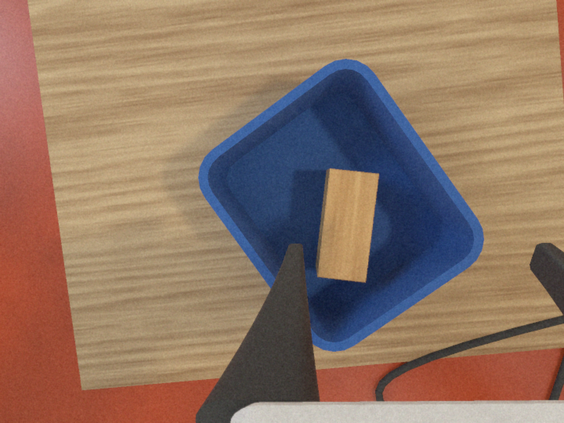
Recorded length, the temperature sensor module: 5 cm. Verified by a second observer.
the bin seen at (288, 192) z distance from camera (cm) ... 30.6
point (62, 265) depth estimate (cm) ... 32.2
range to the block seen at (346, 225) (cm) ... 26.6
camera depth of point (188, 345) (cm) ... 31.9
